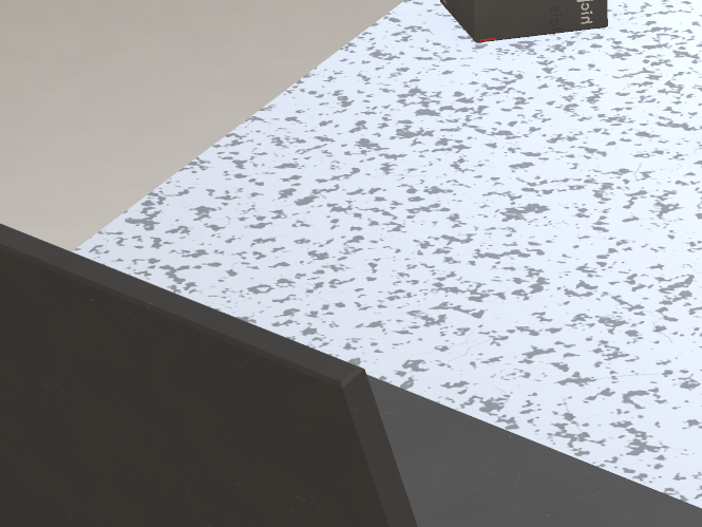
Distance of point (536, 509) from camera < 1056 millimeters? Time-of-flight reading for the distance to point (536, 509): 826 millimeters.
yes

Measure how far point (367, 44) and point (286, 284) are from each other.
219 millimeters

